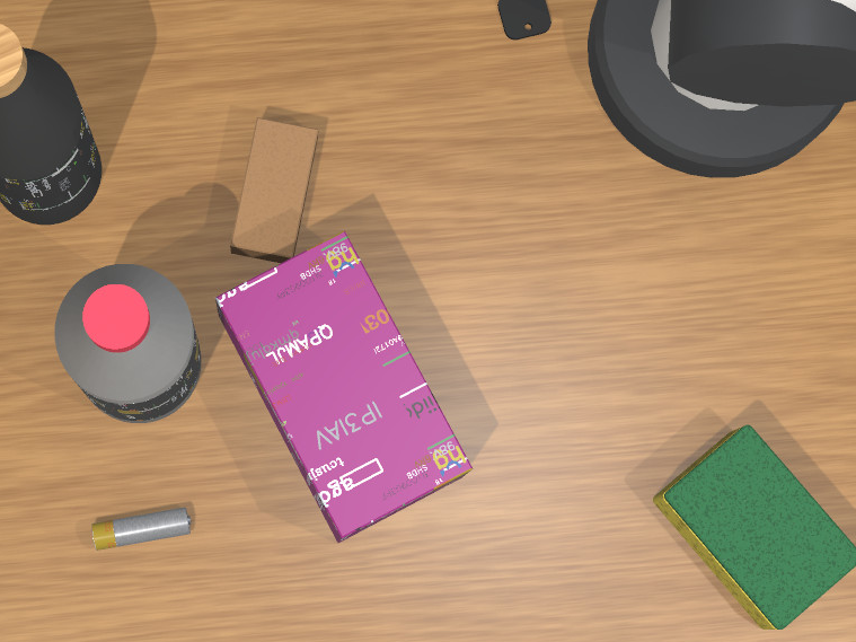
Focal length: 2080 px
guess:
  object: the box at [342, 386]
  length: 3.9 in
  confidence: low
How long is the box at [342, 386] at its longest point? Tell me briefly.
My estimate is 5.4 in.

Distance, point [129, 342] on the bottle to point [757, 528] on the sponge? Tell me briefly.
~13.5 in

